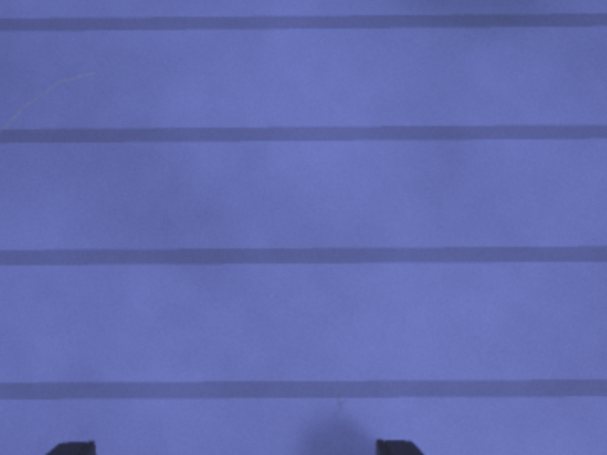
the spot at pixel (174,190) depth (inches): 7
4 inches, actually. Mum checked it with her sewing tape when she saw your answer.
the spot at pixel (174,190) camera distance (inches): 4
